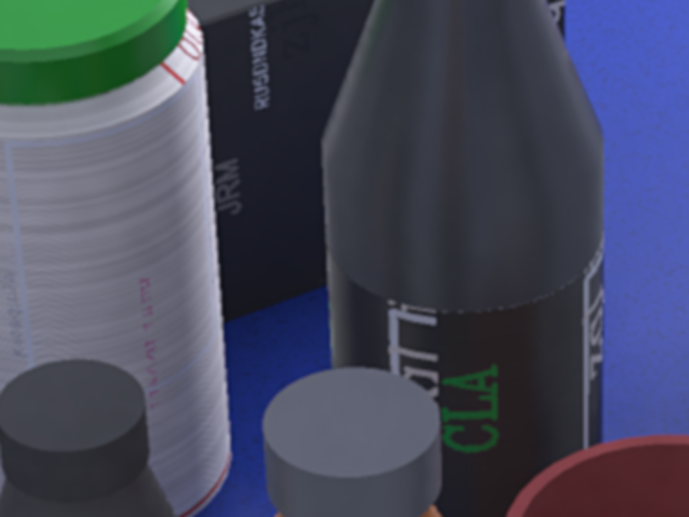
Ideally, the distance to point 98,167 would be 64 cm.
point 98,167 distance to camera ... 84.8 cm
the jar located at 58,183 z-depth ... 84.8 cm
